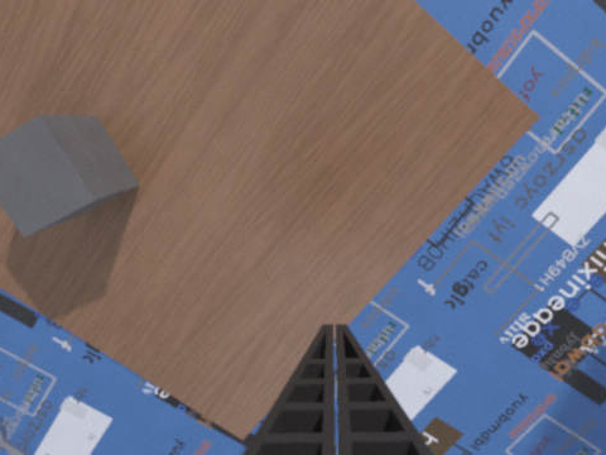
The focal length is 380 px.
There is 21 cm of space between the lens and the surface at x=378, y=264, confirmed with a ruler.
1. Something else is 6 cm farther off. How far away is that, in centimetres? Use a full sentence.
Going by the figure you gave, it's 27 cm.
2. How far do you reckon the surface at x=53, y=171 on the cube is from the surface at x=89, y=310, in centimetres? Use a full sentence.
The direct distance between the surface at x=53, y=171 on the cube and the surface at x=89, y=310 works out to 9.9 cm.
